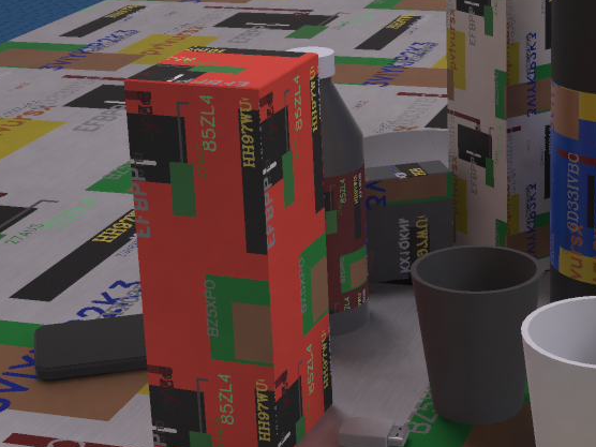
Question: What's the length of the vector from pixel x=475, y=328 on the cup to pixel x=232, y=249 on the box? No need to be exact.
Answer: 5 in

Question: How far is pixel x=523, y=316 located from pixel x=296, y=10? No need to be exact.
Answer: 44 in

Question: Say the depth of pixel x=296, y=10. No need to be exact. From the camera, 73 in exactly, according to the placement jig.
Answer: 73 in

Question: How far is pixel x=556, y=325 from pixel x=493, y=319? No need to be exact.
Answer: 3 in

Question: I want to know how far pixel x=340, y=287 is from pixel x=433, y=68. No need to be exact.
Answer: 27 in

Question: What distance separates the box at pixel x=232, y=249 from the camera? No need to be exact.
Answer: 29 in

